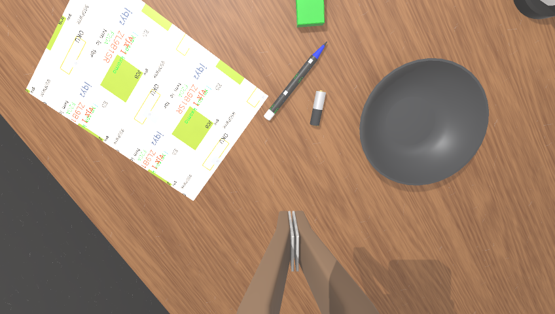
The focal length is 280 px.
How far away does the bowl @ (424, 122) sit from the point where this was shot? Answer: approx. 16.5in
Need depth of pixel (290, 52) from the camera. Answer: approx. 15.7in
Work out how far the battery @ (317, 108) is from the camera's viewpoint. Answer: approx. 15.9in
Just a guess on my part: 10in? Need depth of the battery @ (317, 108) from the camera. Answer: approx. 15.9in
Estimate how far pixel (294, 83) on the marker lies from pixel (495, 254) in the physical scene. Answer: approx. 17.7in
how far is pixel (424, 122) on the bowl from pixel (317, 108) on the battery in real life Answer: approx. 6.4in
